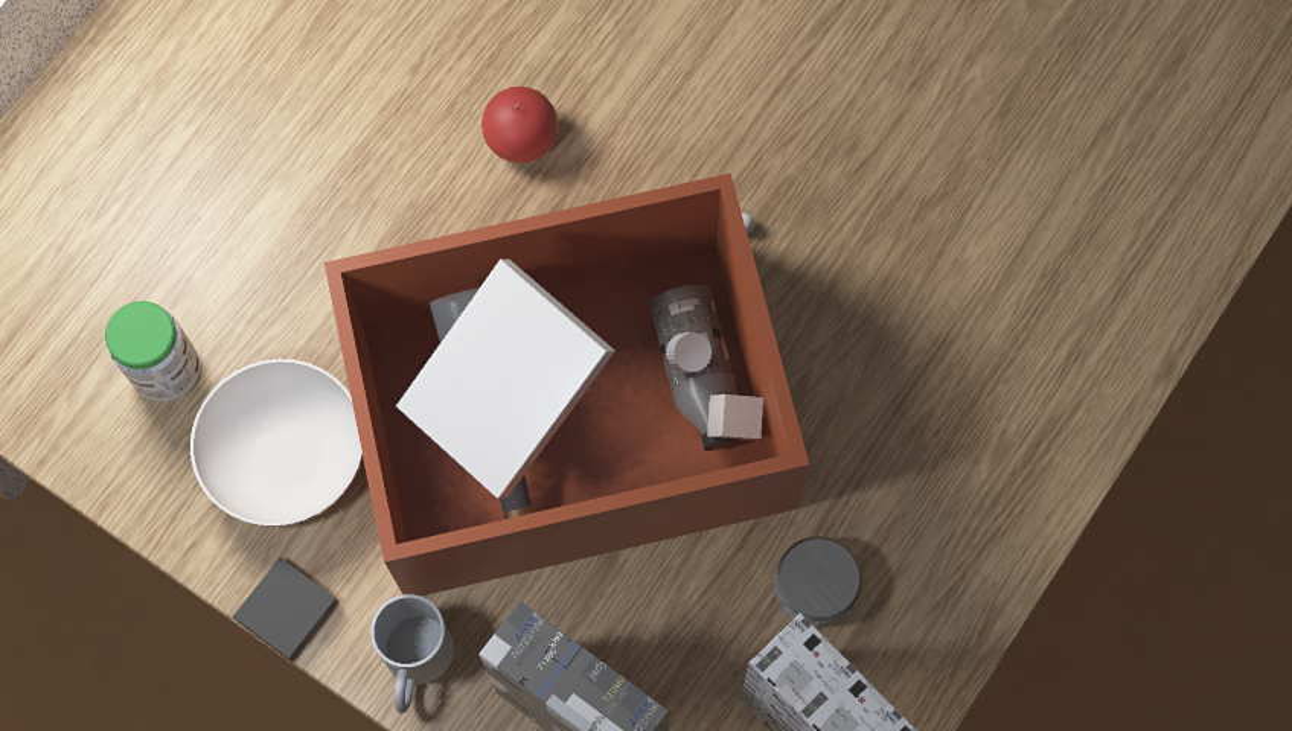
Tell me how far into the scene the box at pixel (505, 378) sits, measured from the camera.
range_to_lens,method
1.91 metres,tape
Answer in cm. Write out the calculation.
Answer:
Depth ~ 191.0 cm (as stated)
So the depth is 191.0 cm.
